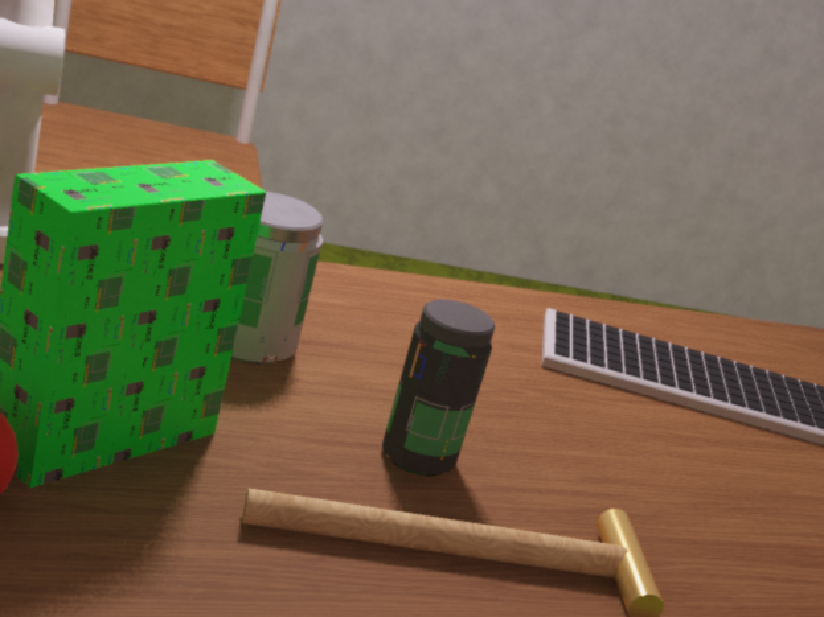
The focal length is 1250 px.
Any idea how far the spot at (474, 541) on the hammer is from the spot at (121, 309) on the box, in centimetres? roughly 29.9cm
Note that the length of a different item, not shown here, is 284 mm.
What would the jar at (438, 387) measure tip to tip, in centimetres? roughly 14.3cm
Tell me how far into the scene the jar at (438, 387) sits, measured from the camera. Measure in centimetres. roughly 97.5cm
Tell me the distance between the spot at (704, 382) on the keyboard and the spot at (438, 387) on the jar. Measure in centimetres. roughly 42.4cm
